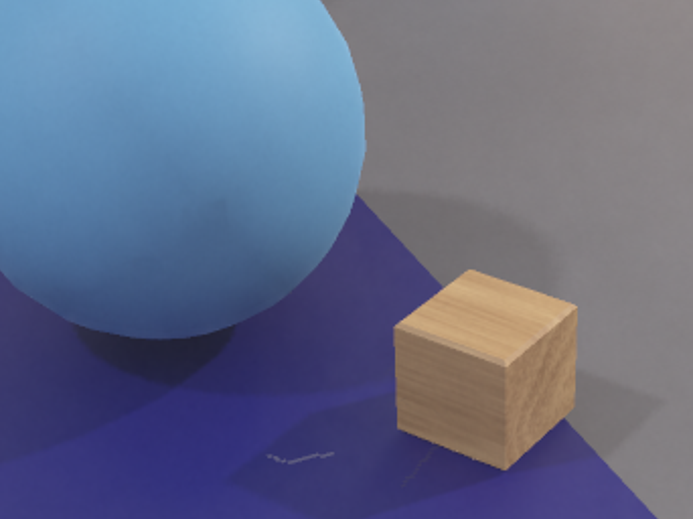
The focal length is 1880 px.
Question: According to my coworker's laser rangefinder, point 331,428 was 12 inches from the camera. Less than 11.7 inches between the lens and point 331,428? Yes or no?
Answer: no

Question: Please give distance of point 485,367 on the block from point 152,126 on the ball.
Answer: 2.4 inches

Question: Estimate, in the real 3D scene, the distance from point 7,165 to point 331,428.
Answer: 2.6 inches

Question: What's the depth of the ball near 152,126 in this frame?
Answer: 11.3 inches

